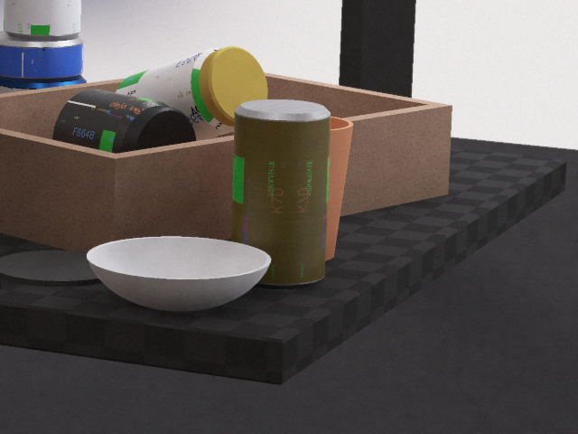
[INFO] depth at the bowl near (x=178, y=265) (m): 1.59
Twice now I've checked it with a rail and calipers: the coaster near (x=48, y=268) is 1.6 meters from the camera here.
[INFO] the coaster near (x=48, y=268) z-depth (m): 1.6
